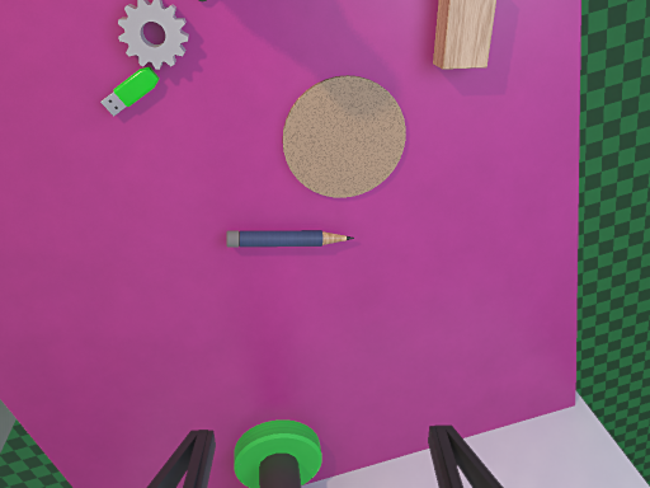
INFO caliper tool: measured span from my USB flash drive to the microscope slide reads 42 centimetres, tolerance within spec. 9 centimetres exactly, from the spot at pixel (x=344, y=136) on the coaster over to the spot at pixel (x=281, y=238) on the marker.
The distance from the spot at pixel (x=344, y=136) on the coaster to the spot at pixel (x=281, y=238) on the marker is 9 centimetres.
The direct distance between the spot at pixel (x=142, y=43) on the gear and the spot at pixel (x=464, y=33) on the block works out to 20 centimetres.
